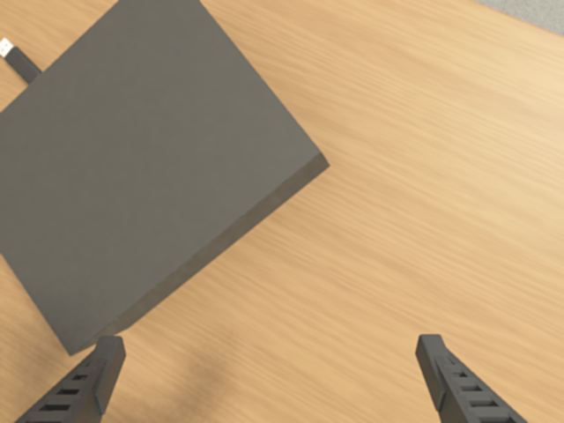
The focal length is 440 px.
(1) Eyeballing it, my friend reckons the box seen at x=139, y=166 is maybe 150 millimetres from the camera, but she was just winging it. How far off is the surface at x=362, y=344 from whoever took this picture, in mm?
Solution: ~317 millimetres
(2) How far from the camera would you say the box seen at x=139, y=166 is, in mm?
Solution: ~270 millimetres
